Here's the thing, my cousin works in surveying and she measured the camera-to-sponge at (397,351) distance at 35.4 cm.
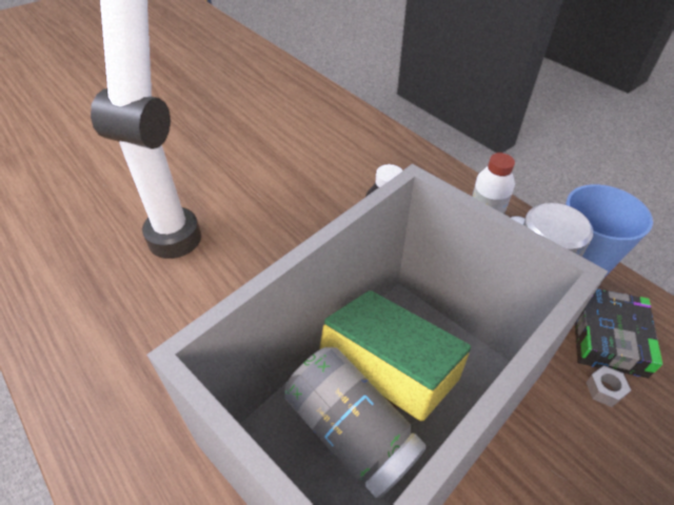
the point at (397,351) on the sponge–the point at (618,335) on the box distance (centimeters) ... 22.8
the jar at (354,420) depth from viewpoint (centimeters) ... 31.9
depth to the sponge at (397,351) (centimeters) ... 35.4
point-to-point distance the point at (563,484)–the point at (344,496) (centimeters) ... 17.2
